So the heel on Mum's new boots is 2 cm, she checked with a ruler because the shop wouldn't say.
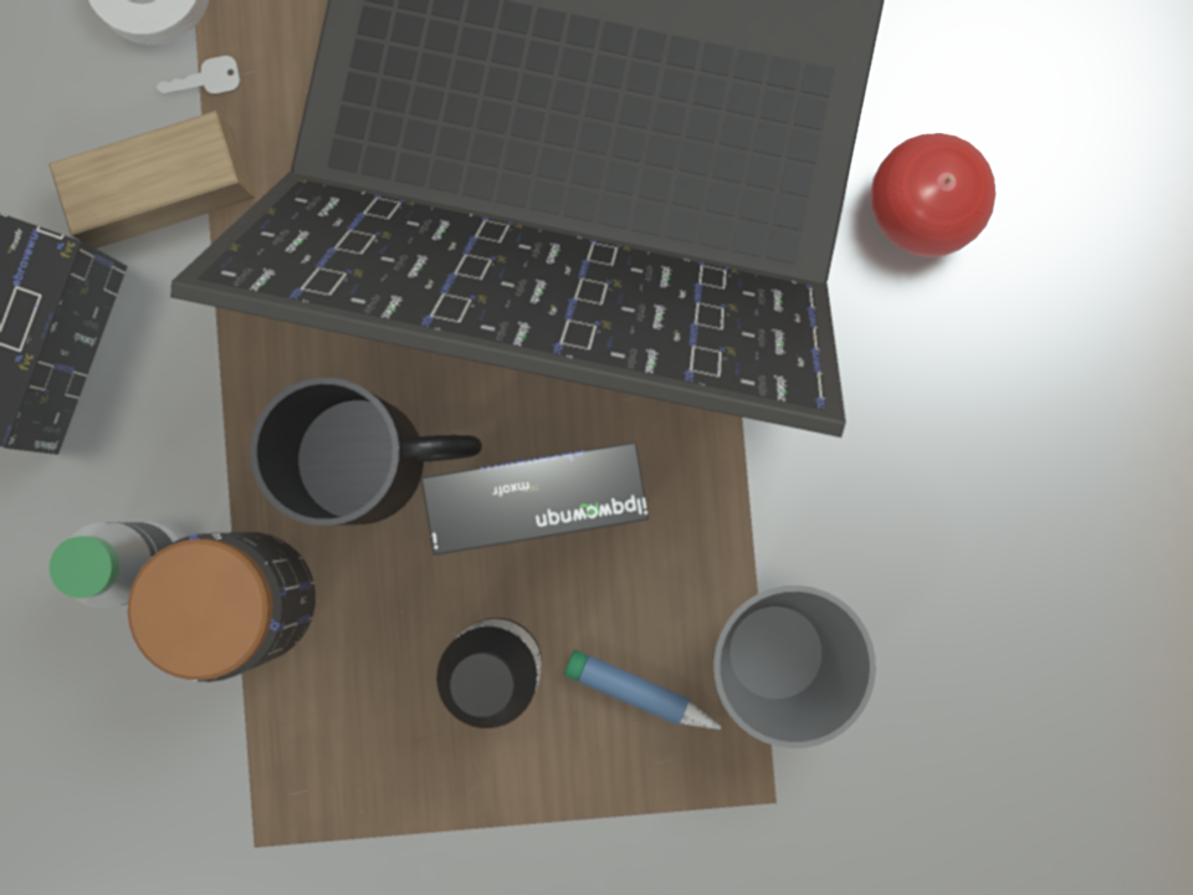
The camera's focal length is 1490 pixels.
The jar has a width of 7.2 cm.
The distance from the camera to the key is 83.6 cm.
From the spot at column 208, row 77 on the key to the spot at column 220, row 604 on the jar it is 31.1 cm.
